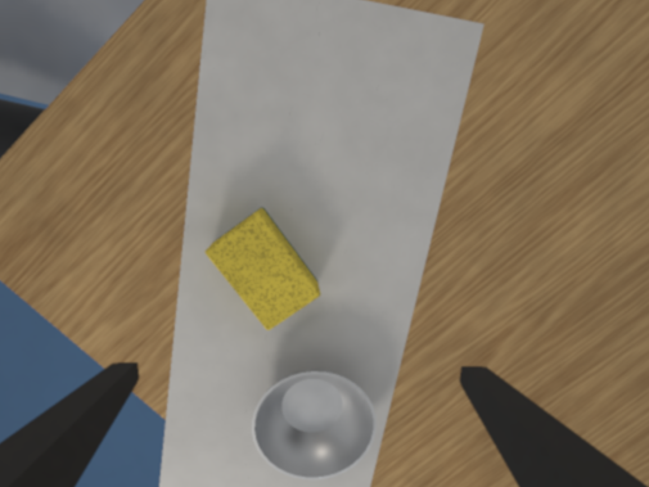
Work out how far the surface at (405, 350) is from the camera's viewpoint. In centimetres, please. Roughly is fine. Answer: 40 centimeters
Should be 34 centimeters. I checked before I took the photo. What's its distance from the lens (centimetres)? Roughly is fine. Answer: 34 centimeters
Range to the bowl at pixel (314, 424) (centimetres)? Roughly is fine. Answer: 34 centimeters
